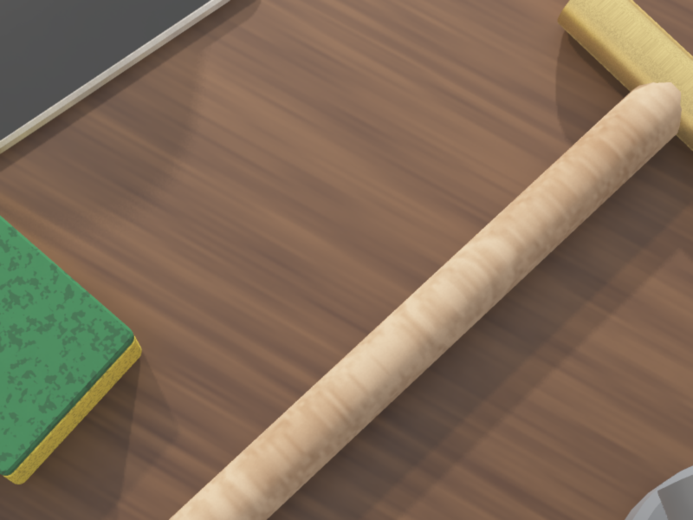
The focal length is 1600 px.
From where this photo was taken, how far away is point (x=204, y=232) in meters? approx. 0.64 m
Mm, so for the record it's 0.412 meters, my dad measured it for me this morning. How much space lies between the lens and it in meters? 0.412 m
